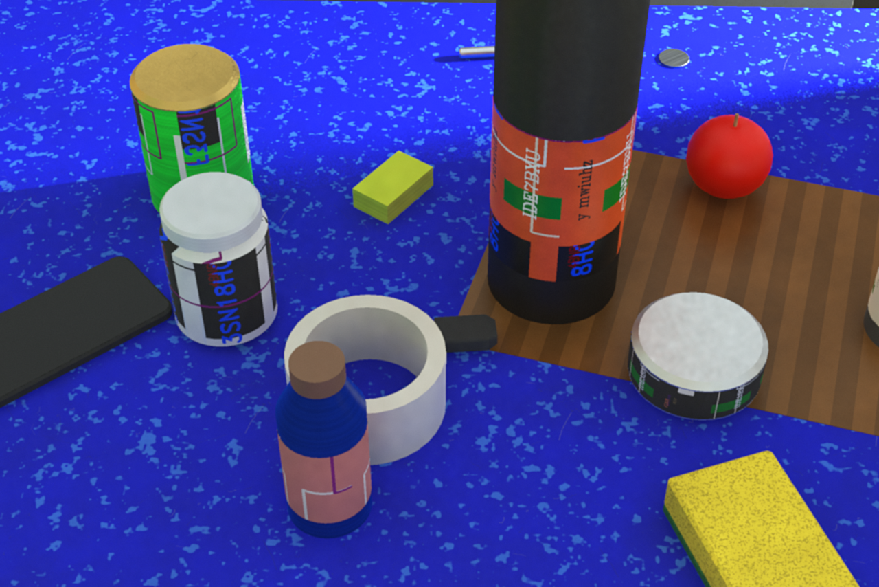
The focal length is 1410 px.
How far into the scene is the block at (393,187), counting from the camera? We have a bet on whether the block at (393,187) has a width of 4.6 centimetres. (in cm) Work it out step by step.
Physical size ≈ 3.7 cm
Edge pixels: (377, 168), (409, 205)
Apparent size = √((409 − 377)² + (205 − 168)²) = 49 px
Distance from the camera = focal length × physical size ÷ apparent size = 1410 × 3.7 ÷ 49 = 106.5 cm
